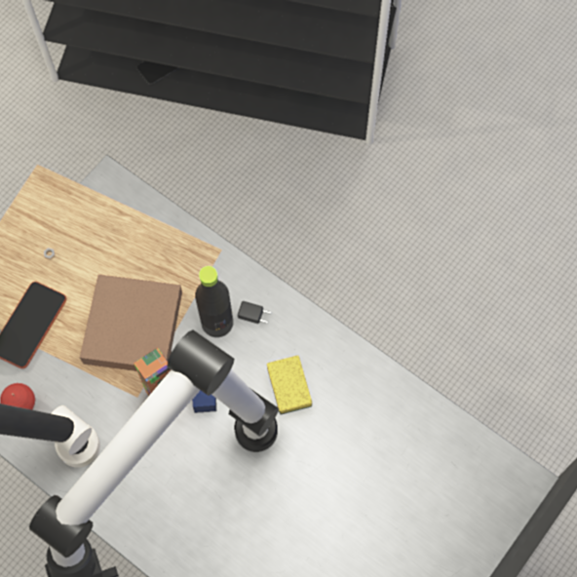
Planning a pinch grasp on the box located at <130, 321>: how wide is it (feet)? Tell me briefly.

Maybe 0.5 ft.

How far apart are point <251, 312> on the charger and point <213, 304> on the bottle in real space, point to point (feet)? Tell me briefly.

roughly 0.5 ft

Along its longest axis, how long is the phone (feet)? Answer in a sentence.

I make the phone about 0.5 ft.

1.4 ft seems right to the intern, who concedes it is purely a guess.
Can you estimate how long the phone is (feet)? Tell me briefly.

close to 0.5 ft

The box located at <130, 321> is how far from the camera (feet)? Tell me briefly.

Maybe 6.8 ft.

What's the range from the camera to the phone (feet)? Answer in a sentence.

It's about 6.9 ft away.

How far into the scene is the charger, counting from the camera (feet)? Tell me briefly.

Looks like 6.8 ft.

